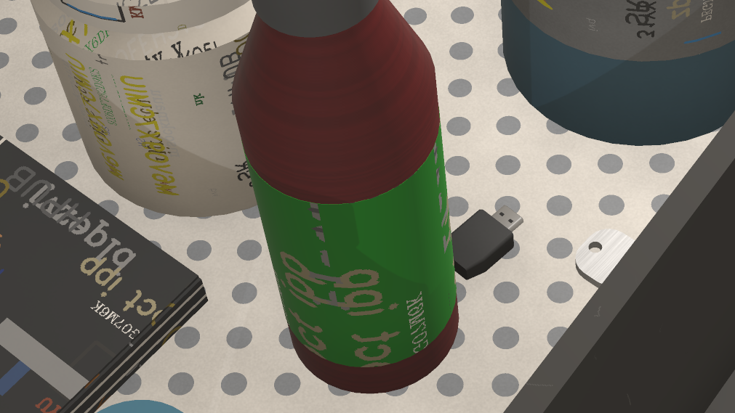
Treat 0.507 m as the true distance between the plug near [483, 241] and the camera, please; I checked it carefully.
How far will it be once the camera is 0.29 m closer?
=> 0.217 m
